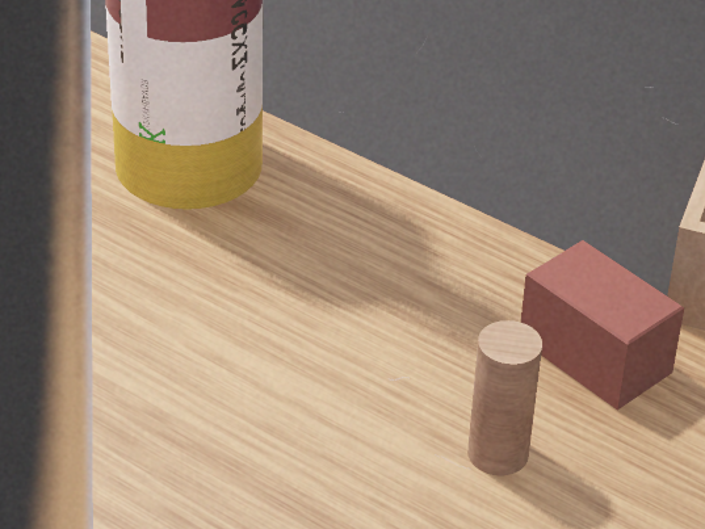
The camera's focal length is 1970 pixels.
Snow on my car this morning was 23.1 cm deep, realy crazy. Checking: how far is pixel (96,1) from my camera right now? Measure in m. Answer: roughly 1.139 m
